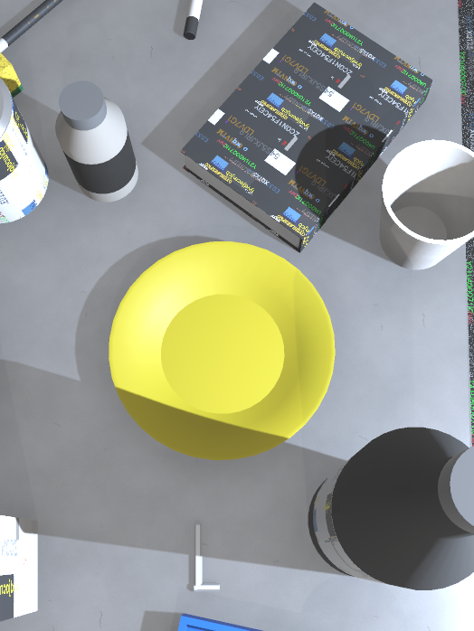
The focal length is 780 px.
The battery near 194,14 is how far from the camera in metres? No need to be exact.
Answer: 0.66 m or so.
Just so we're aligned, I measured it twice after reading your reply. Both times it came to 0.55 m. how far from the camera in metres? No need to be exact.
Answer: Depth: 0.55 m.
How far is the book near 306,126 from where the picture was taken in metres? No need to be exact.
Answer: It's 0.51 m away.
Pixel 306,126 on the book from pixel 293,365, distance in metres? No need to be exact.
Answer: 0.16 m
